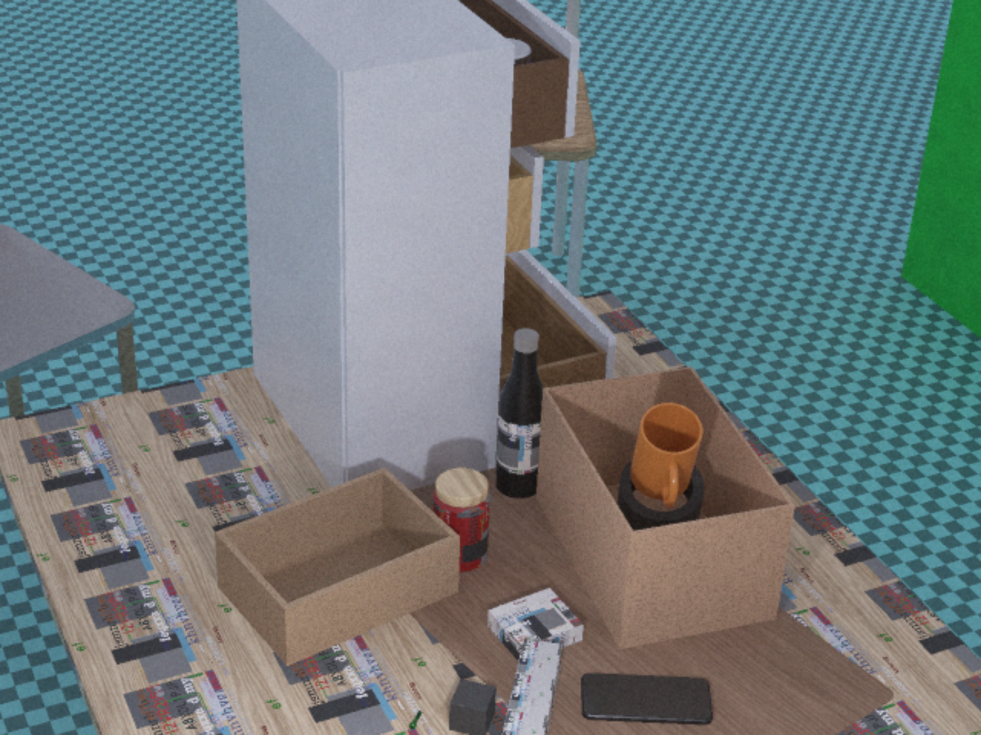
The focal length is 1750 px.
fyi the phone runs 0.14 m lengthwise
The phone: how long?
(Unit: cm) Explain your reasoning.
Actual span ≈ 14.0 cm (from the question)
There's nothing to calculate: the length is 14.0 cm.
